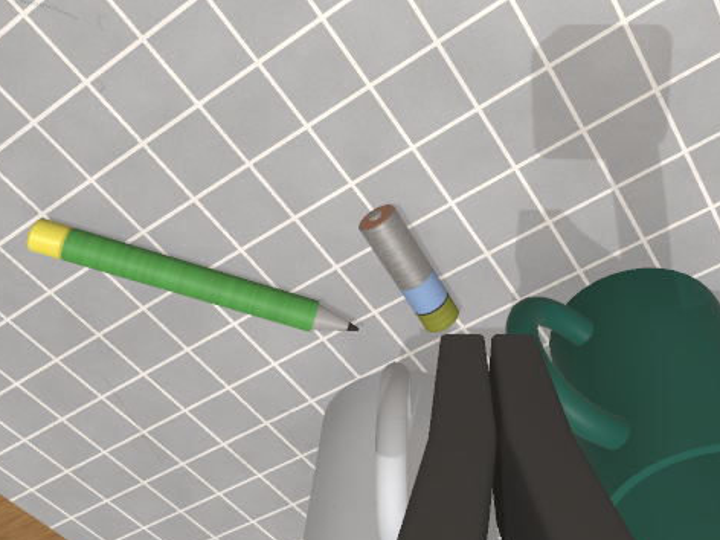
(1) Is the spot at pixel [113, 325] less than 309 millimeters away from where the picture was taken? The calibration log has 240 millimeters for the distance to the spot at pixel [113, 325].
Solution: Yes
